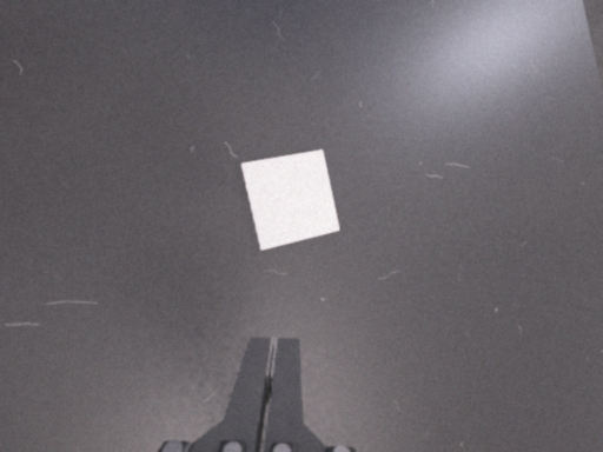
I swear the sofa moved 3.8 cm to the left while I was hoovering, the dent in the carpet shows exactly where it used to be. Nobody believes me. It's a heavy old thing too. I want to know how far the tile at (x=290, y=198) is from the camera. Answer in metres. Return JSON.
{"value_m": 0.25}
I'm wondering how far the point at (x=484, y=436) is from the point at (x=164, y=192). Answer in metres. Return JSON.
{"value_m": 0.371}
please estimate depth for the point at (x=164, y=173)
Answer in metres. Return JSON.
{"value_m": 0.226}
